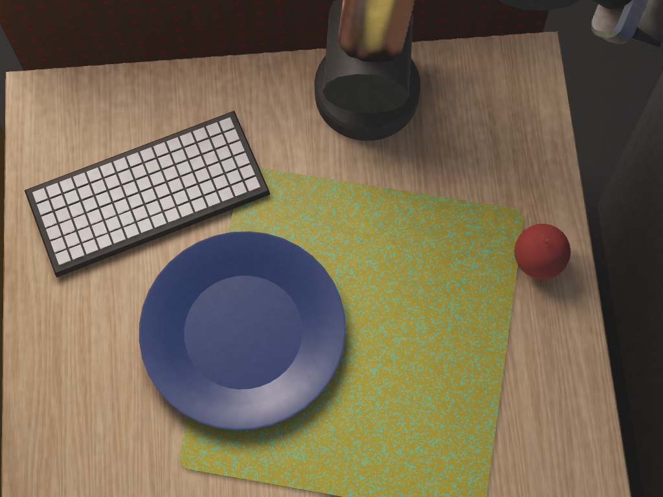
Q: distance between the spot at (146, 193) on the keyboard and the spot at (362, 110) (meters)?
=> 0.31 m
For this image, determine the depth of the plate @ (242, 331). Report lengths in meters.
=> 1.64 m
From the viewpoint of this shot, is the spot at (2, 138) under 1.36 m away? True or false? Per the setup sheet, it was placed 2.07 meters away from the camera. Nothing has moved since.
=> false
